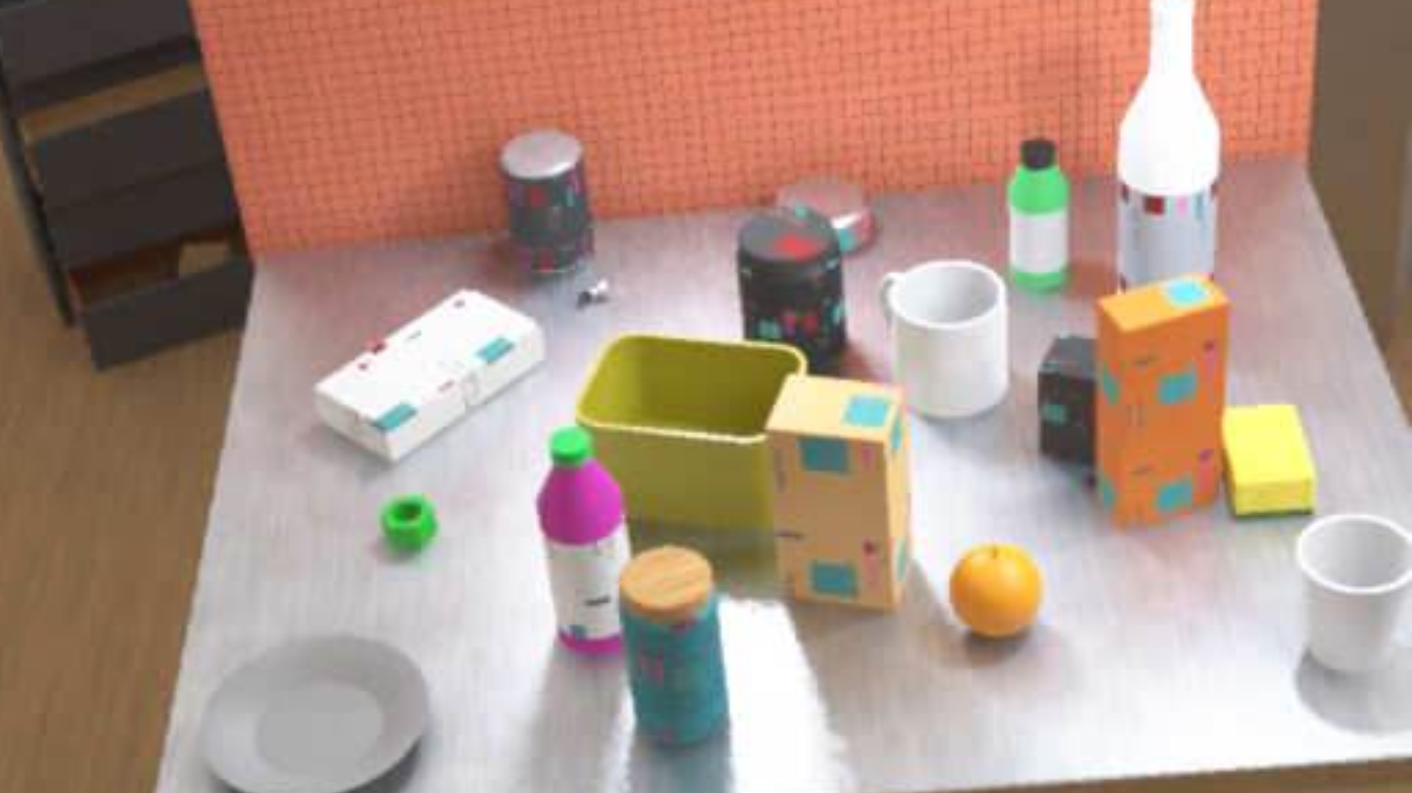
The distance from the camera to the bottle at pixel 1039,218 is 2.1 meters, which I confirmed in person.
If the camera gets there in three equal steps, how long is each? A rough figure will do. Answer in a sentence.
It works out to 0.7 meters.

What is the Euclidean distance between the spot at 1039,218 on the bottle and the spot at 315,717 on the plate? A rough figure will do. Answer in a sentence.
I get 0.7 meters.

